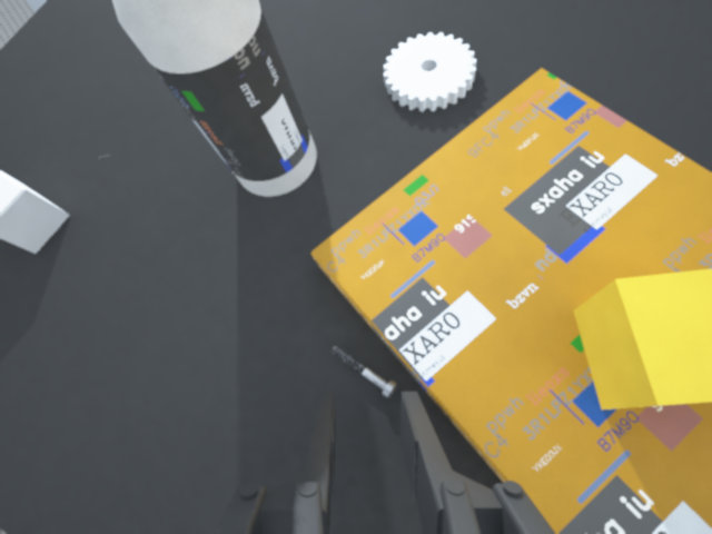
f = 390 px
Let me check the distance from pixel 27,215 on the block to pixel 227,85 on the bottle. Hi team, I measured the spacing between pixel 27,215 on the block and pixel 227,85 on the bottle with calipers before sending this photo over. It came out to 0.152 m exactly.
Based on your figure, 0.152 m.
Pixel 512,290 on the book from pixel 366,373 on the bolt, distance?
0.069 m
